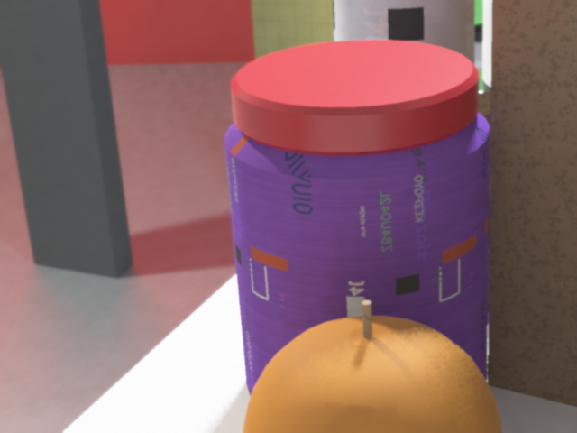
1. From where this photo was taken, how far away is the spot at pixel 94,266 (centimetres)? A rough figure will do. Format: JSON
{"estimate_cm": 228}
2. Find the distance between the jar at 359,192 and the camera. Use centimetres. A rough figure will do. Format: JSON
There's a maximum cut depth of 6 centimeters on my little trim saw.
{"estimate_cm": 32}
